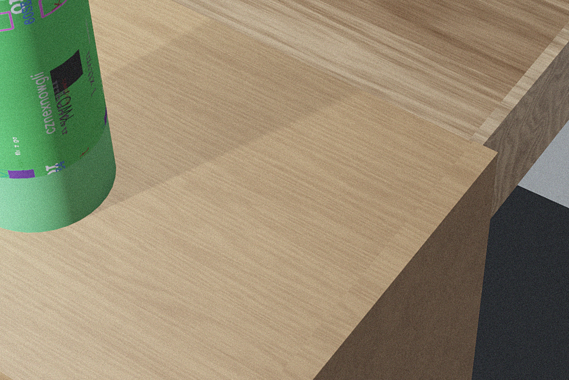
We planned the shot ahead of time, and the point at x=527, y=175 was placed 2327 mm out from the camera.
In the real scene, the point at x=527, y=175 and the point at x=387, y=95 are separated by 1476 mm, point to point.
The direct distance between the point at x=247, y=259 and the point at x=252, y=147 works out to 67 mm.
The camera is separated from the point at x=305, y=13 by 933 mm.
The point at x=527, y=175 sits 2327 mm from the camera.
